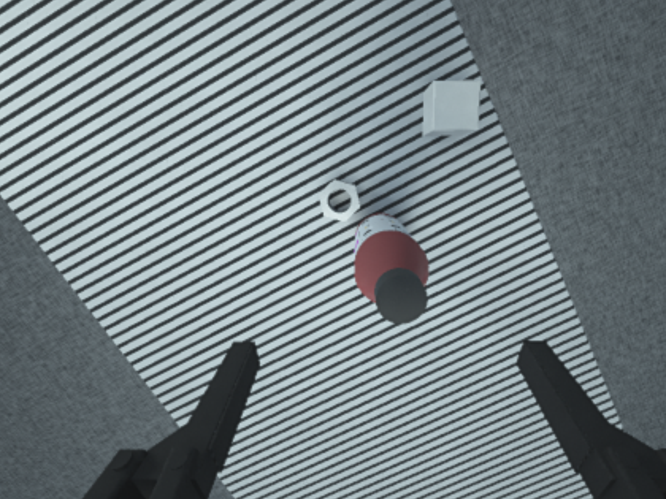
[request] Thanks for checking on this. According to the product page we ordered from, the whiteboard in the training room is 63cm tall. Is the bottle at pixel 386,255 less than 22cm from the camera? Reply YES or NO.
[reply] YES
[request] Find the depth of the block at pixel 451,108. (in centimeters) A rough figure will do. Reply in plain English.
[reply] The range from the camera to the block at pixel 451,108 is 24cm.
